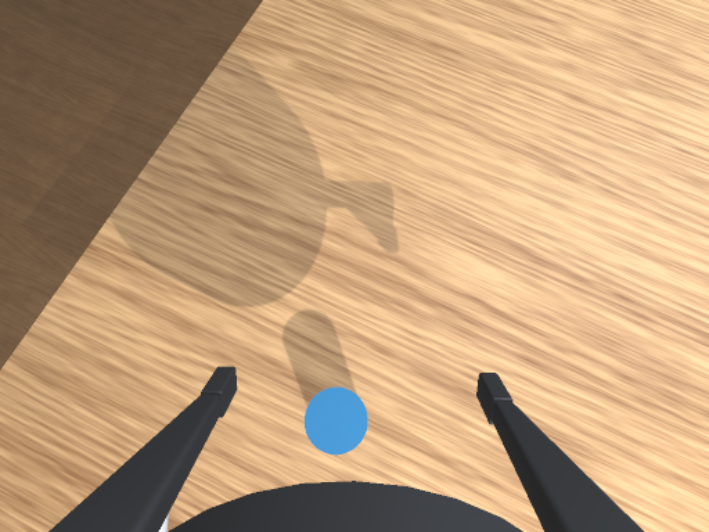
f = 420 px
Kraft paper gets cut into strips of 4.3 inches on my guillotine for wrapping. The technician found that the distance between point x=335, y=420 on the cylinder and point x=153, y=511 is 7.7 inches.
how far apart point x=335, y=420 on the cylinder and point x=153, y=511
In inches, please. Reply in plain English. From what you told me, 7.7 inches.
